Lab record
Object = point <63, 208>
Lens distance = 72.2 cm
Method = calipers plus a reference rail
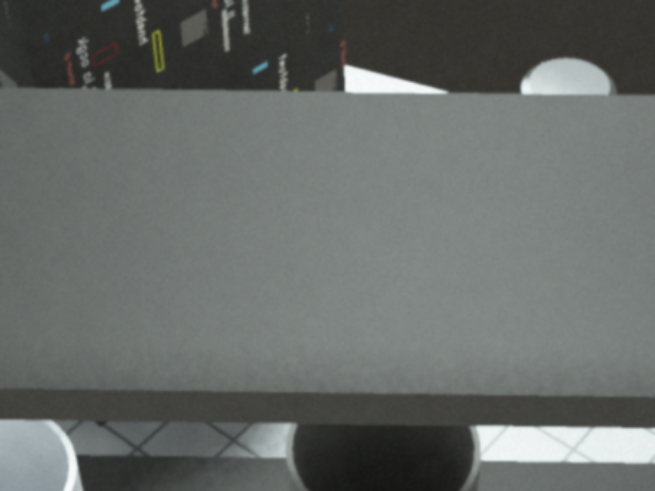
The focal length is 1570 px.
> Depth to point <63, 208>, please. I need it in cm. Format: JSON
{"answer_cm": 72.2}
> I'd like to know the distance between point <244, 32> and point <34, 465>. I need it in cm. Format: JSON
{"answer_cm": 28.8}
